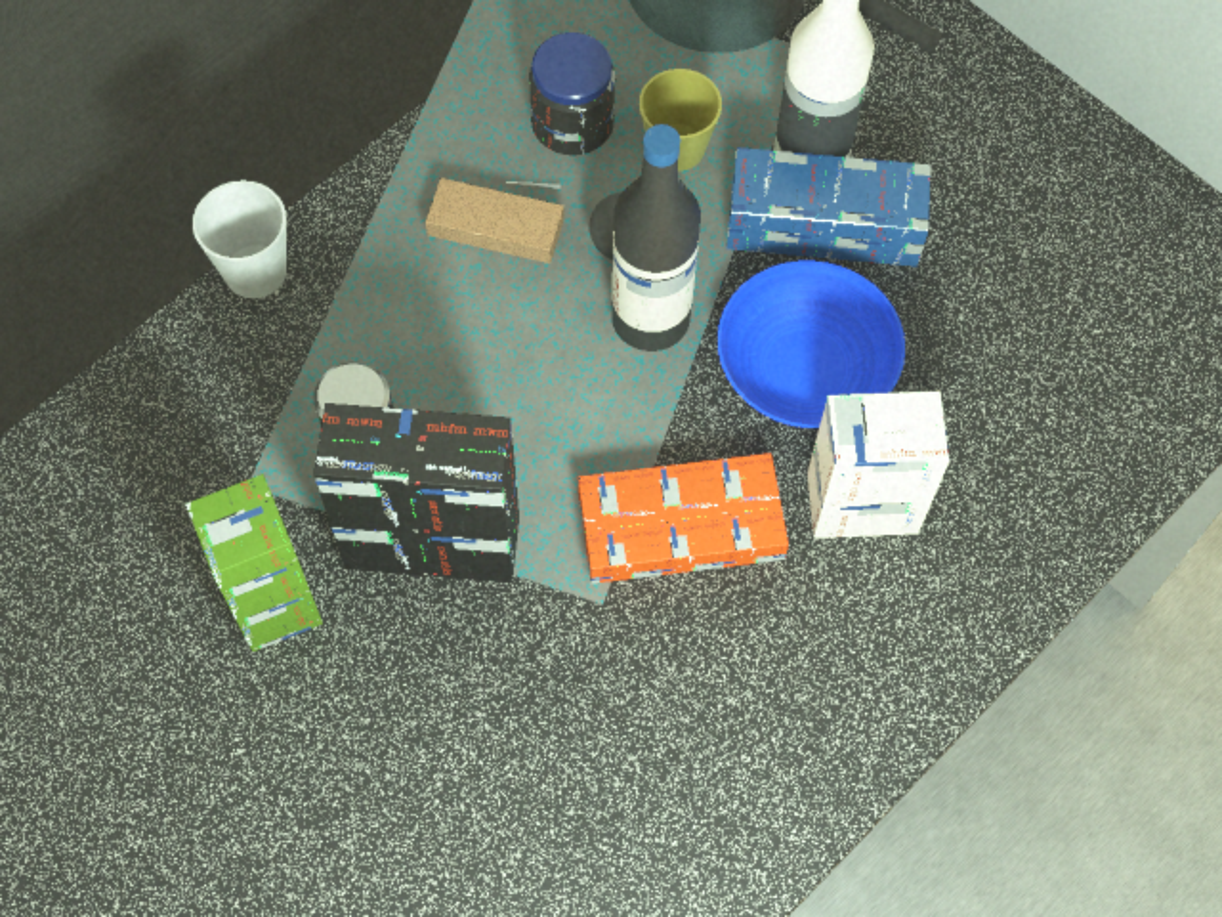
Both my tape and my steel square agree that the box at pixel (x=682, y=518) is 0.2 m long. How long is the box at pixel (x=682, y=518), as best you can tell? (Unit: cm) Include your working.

Actual size = 20.0 cm (as stated)
Answer: 20.0 cm
